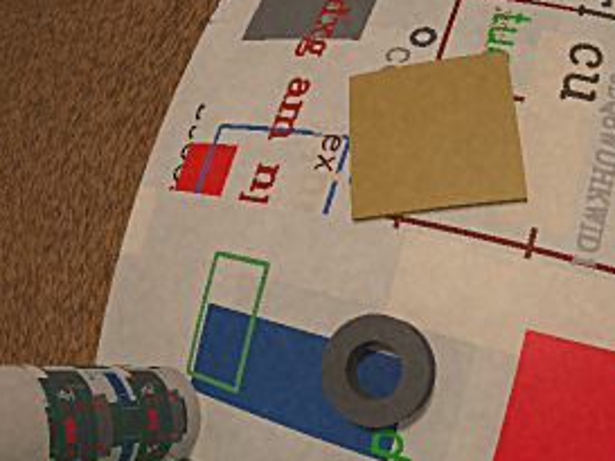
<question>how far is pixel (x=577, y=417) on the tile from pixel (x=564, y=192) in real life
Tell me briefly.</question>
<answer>Straight-line distance, pixel (x=577, y=417) on the tile to pixel (x=564, y=192): 125mm.</answer>
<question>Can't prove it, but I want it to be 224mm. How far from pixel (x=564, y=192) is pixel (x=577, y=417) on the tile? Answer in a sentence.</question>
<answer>Between pixel (x=577, y=417) on the tile and pixel (x=564, y=192), the distance is 125mm.</answer>
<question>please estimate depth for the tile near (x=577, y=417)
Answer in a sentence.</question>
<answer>The camera is separated from the tile near (x=577, y=417) by 205mm.</answer>
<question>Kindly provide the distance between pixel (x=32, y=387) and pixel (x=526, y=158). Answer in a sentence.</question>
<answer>As the crow flies, pixel (x=32, y=387) to pixel (x=526, y=158) is 288mm.</answer>
